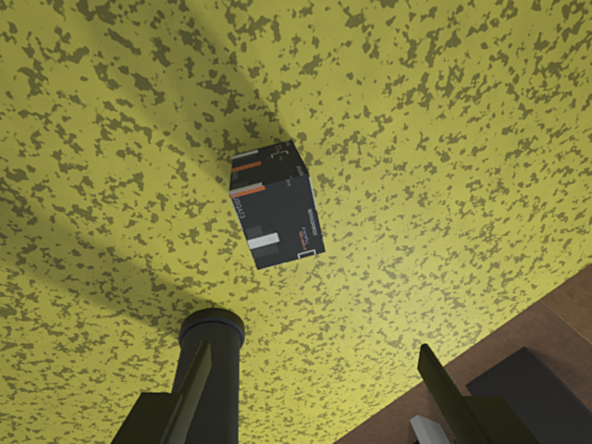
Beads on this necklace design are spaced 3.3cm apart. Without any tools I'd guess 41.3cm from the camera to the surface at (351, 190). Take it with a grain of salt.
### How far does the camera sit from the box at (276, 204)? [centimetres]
~23.3cm

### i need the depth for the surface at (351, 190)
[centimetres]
~34.7cm

